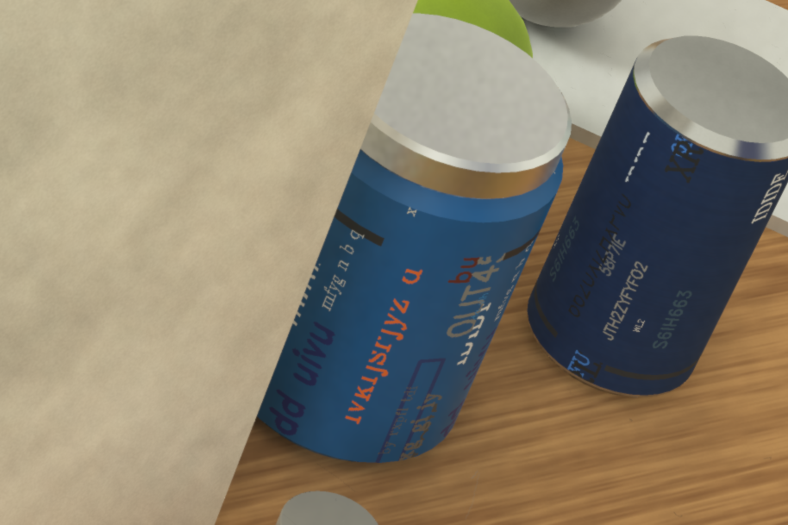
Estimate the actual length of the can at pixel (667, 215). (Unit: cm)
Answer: 13.3
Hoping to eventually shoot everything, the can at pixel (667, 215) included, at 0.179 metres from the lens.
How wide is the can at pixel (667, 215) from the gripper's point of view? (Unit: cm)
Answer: 6.5
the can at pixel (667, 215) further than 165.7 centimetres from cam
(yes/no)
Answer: No.
